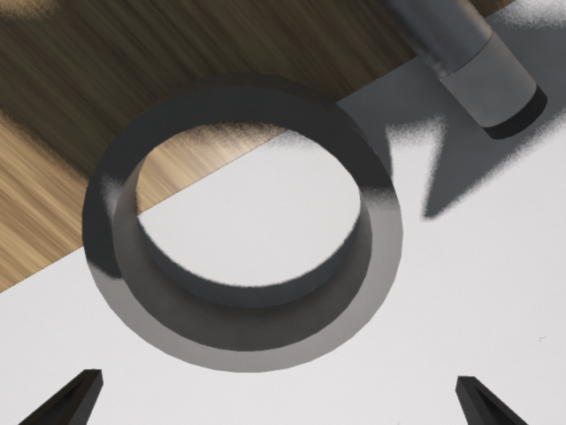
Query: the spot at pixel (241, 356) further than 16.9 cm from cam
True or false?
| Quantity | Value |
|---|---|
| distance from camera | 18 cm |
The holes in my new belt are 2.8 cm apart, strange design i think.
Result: True.
